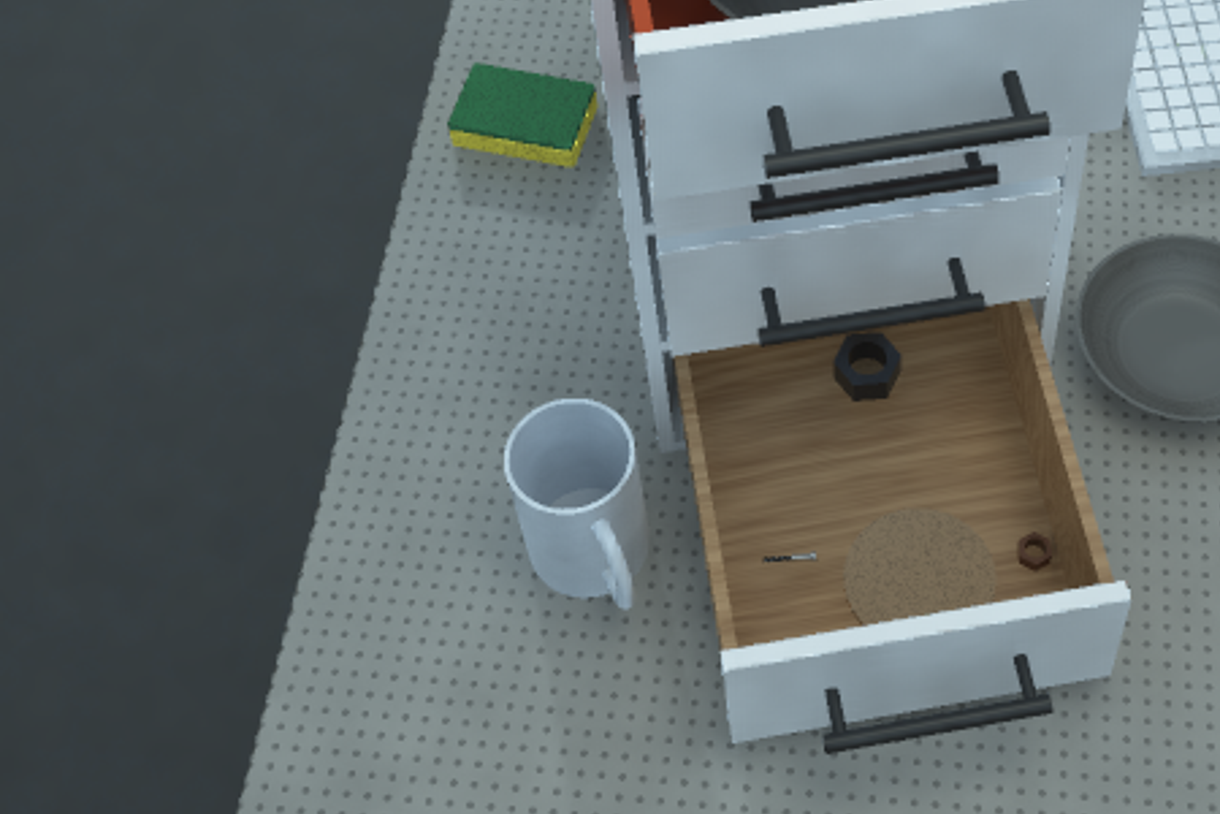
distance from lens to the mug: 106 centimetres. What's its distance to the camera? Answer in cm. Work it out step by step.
Distance from the camera = 106.0 cm (your figure)
There's nothing to calculate: the depth is 106.0 cm.
